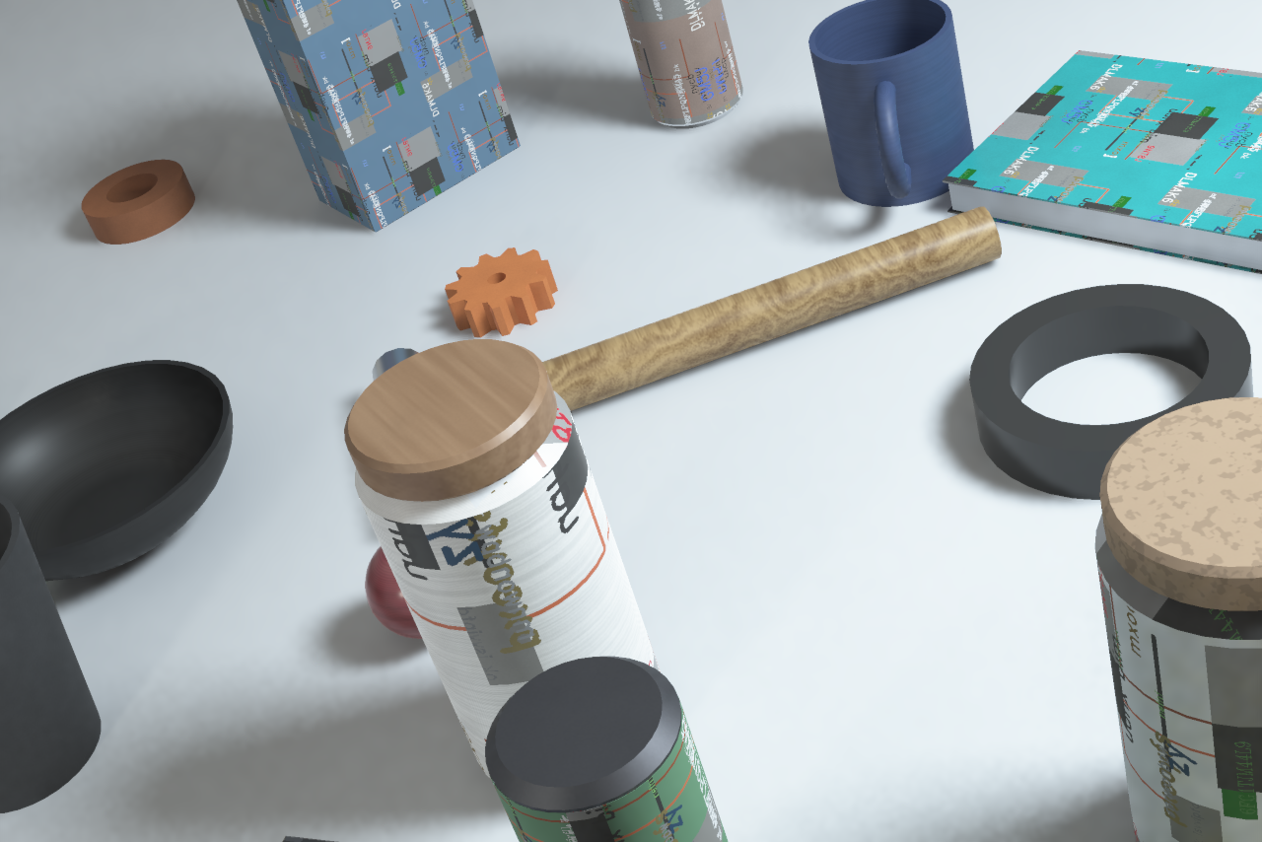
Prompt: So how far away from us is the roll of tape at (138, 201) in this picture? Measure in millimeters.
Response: Approx. 1058 mm.

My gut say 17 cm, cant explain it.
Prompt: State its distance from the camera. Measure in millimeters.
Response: Approx. 1058 mm.

